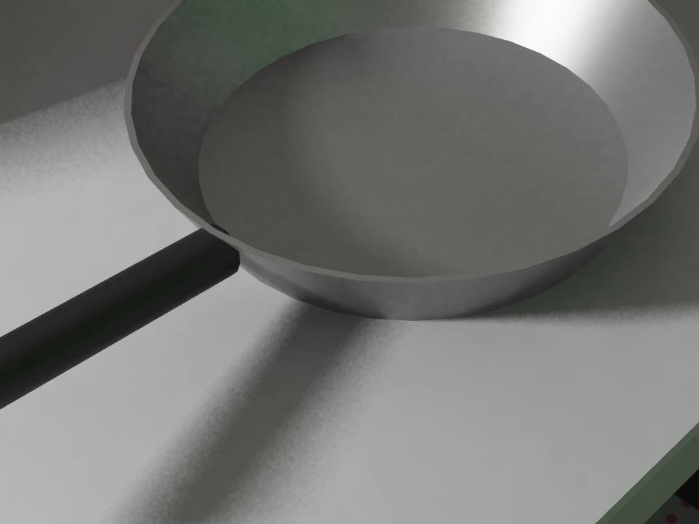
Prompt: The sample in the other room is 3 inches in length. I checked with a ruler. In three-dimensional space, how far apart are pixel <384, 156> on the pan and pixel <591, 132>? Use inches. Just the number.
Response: 4

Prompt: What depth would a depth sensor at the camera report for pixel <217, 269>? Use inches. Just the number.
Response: 25

